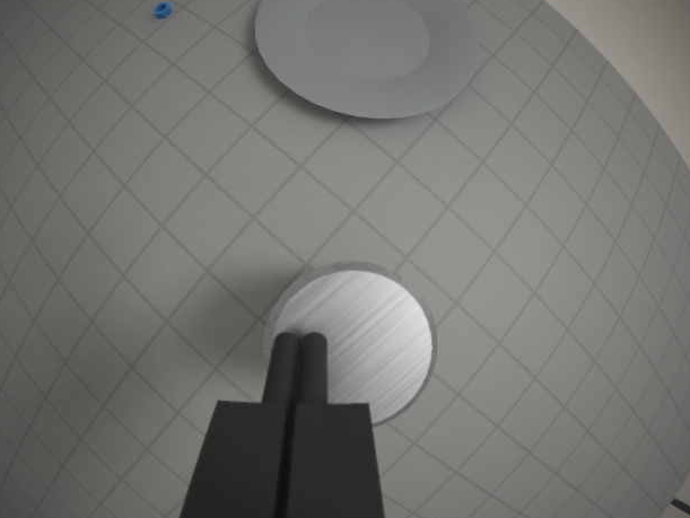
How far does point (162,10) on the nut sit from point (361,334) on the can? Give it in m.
Roughly 0.346 metres.
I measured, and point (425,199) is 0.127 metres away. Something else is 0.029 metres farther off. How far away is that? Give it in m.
Going by the figure you gave, it's 0.156 metres.
